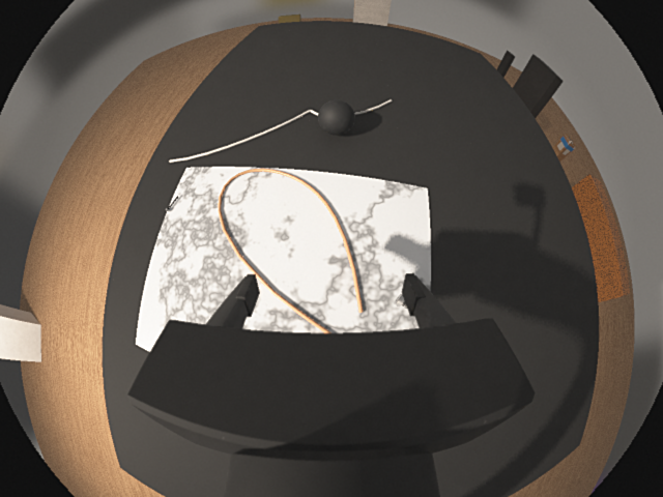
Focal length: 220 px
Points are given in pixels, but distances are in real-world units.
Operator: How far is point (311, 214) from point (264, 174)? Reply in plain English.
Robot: A straight line from point (311, 214) to point (264, 174) would be 0.095m long.
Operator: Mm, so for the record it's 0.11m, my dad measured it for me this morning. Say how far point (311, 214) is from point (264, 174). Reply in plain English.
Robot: Measured in 3D, the distance from point (311, 214) to point (264, 174) is 0.11m.
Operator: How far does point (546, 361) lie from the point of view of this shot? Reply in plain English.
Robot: The distance from the camera to point (546, 361) is 0.237m.
